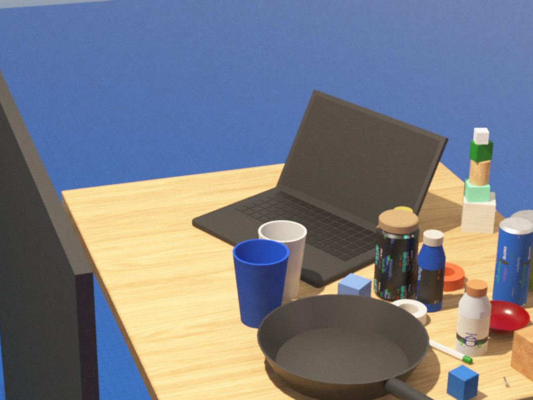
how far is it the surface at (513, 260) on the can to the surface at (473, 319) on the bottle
about 16 cm
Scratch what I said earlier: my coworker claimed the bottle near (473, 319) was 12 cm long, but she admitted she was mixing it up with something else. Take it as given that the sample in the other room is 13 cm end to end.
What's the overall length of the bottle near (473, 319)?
about 11 cm
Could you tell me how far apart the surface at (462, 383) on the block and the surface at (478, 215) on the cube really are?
about 52 cm
